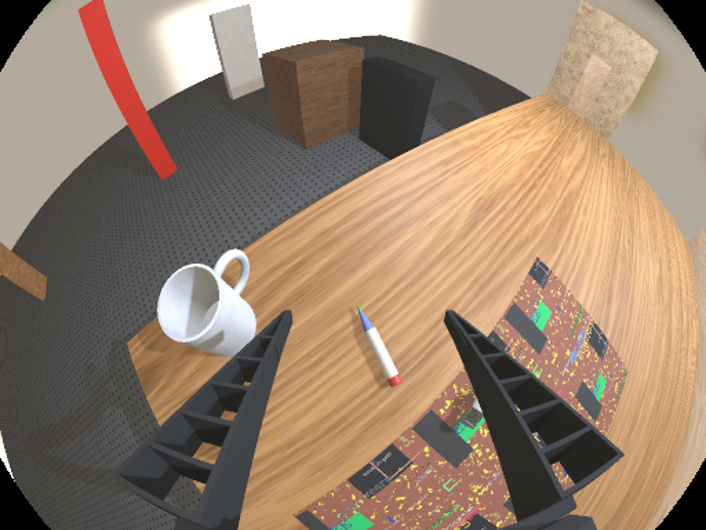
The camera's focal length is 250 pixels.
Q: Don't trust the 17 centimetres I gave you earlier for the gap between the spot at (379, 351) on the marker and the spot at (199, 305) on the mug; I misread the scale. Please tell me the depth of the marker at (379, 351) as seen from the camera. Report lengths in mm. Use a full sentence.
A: The range from the camera to the marker at (379, 351) is 234 mm.
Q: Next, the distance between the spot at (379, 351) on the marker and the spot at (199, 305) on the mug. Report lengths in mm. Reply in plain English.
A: Straight-line distance, the spot at (379, 351) on the marker to the spot at (199, 305) on the mug: 200 mm.
